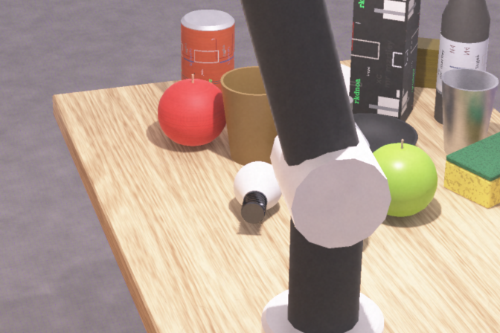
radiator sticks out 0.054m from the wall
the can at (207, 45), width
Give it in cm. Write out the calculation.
Depth ≈ 149.1 cm
Endpoints: (181, 50), (234, 50)
Apparent size = 234 - 181 = 53 px
Focal length ≈ 1210 px
True size = depth × apparent size / focal length = 149.1 × 53 / 1210 = 6.5 cm
